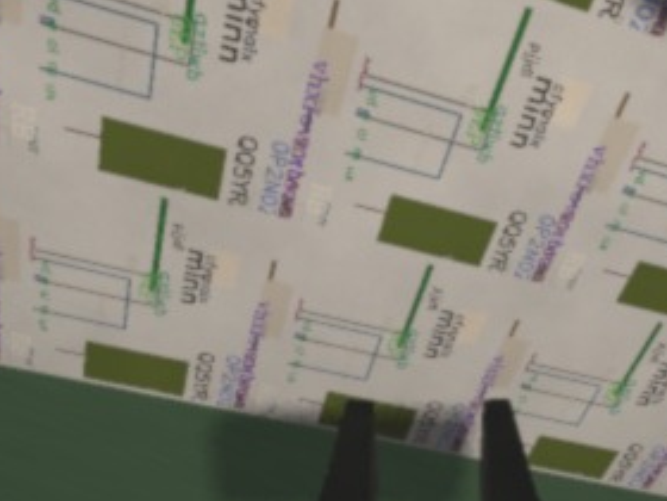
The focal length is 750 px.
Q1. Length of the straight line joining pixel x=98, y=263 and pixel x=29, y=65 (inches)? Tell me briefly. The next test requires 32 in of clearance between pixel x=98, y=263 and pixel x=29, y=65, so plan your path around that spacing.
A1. Looks like 2.2 in.

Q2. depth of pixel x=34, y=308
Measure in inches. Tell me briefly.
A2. 9.1 in from the camera.

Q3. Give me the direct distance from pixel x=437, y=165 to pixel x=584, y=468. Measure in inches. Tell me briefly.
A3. Looks like 5.2 in.

